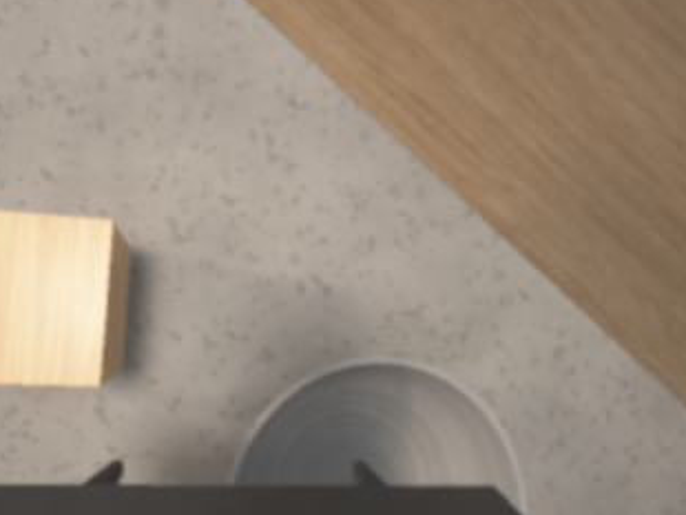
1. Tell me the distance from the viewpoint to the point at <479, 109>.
~56.9 in
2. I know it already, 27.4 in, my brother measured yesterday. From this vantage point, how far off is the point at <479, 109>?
27.4 in
